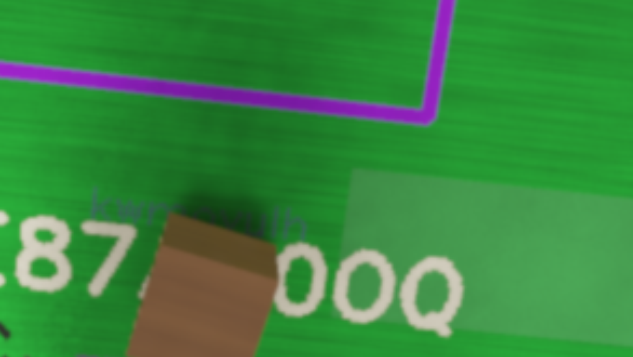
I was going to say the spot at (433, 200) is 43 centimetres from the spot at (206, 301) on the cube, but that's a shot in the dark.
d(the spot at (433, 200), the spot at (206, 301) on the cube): 6.6 centimetres
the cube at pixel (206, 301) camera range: 22.5 centimetres
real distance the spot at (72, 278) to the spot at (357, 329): 7.6 centimetres
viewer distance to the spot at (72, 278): 25 centimetres
